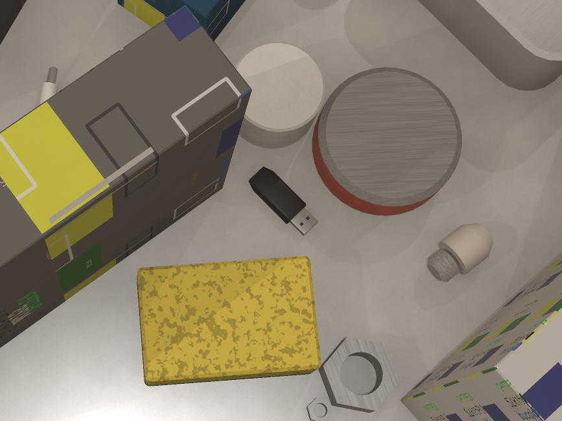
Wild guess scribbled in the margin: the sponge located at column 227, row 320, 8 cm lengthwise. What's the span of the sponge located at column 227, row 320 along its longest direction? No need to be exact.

The overall length of the sponge located at column 227, row 320 works out to 10 cm.

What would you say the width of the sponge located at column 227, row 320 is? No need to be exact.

For the sponge located at column 227, row 320, the width is 7 cm.

